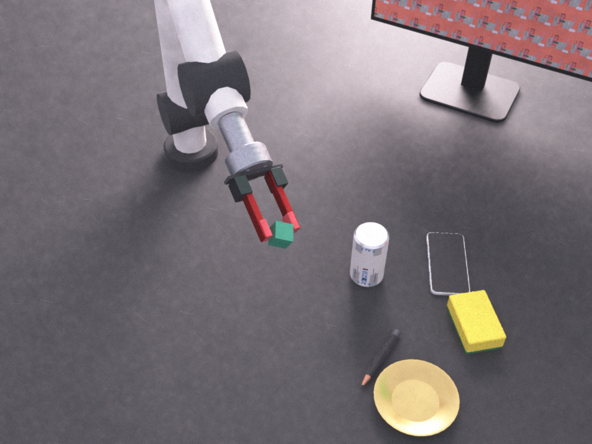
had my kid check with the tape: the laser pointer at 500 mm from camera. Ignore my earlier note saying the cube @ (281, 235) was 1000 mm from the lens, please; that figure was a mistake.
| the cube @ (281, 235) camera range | 1189 mm. |
